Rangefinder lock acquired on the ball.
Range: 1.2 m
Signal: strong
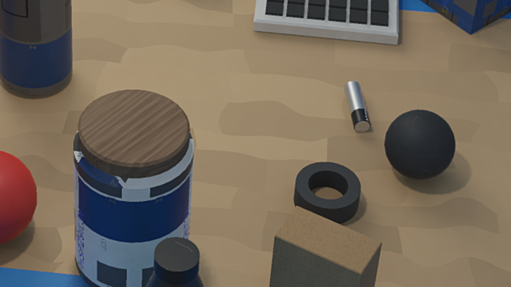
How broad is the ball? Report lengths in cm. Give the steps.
Depth = 120.0 cm, as given
Endpoints: (388, 160), (451, 129)
Apparent span = √((451 - 388)² + (160 - 129)²) = 70 px
Focal length ≈ 1520 px
Actual span = depth × apparent span / focal length = 120.0 × 70 / 1520 = 5.5 cm
